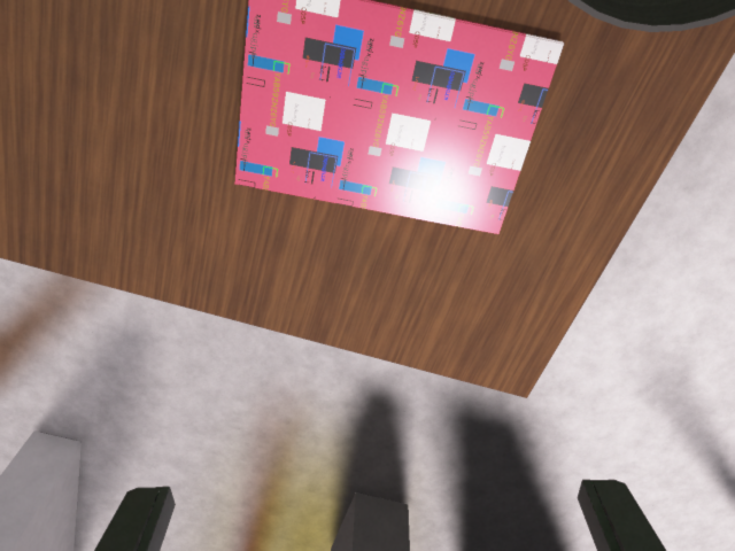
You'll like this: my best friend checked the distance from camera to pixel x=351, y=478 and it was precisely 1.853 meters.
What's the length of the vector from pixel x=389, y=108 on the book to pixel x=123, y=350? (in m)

1.5 meters

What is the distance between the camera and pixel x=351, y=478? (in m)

1.853 meters

